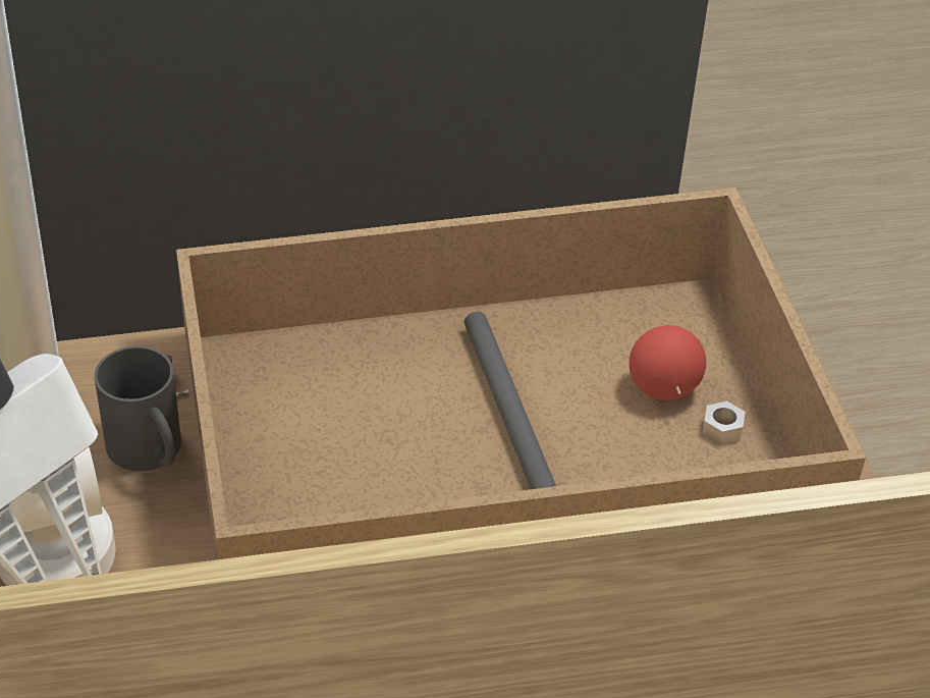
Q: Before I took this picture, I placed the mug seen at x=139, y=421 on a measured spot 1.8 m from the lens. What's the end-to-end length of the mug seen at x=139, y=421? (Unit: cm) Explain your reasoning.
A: Depth = 180.0 cm (given)
Edge pixels: (130, 346), (145, 470)
Apparent size = sqrt((145 - 130)^2 + (470 - 346)^2) = 125 px
Focal length: about 1810 px
Physical size = depth * apparent size / focal length = 180.0 * 125 / 1810 = 12.4 cm
